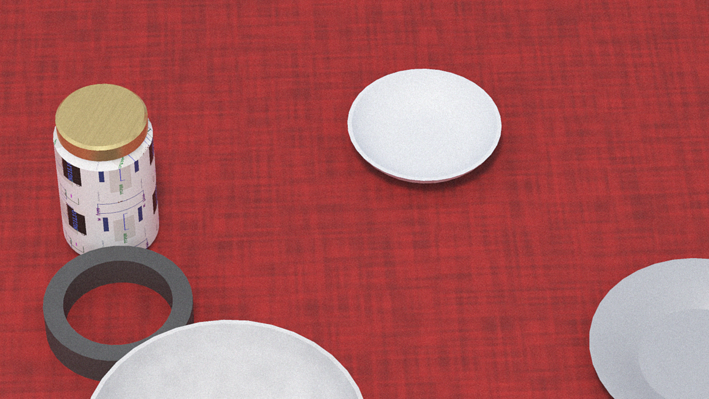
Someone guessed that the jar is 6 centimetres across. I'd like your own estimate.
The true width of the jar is 7 centimetres.
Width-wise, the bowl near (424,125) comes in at 11 centimetres.
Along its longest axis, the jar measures 12 centimetres.
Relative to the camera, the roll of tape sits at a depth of 187 centimetres.
